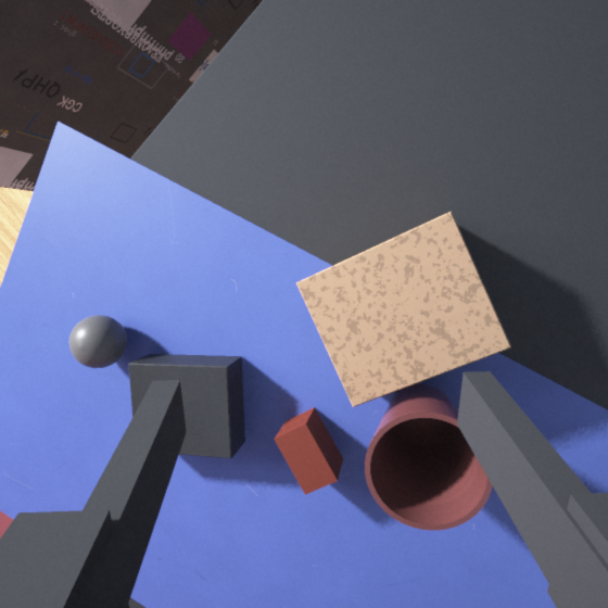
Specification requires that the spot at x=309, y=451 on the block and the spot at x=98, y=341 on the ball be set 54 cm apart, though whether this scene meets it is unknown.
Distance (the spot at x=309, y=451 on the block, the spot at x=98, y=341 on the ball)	17 cm
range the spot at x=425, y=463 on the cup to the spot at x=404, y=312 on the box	11 cm
